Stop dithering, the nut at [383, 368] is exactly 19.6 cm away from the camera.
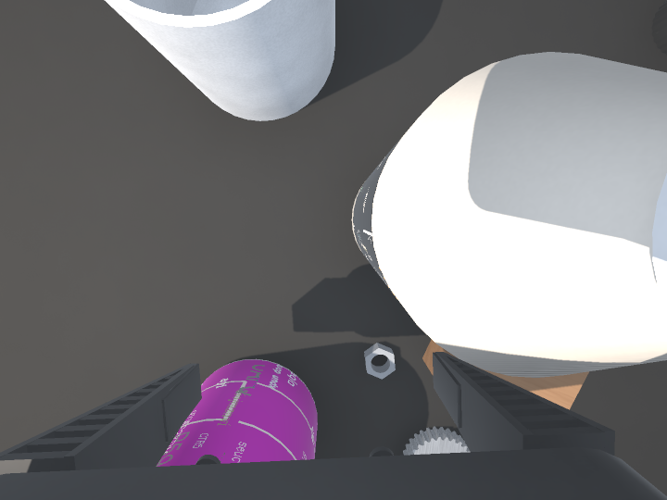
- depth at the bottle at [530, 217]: 4.3 cm
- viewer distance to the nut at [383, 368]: 19.6 cm
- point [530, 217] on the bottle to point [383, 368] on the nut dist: 16.9 cm
